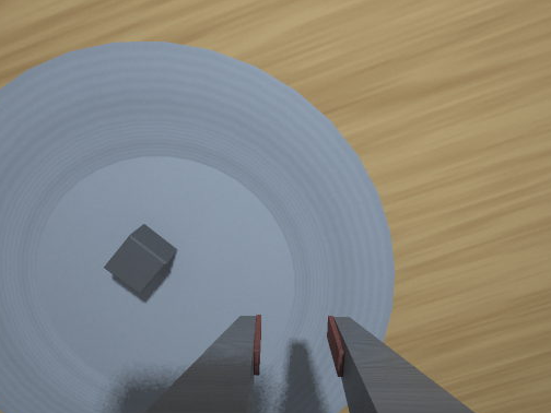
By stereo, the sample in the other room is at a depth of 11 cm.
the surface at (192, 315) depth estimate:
22 cm
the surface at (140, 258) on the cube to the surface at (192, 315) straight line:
5 cm
